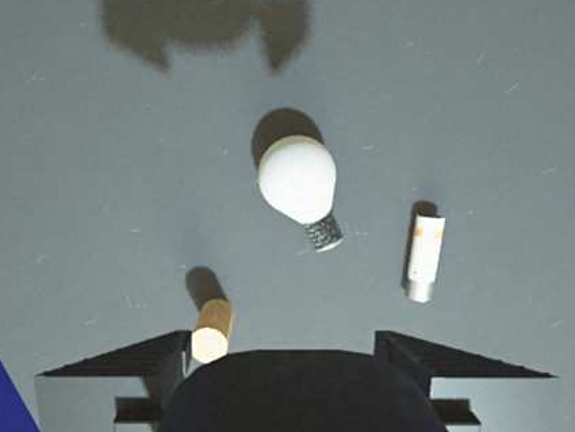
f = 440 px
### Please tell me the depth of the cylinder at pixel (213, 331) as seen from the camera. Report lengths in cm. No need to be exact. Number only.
33

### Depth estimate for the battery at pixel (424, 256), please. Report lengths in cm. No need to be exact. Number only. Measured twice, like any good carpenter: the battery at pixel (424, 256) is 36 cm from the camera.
36

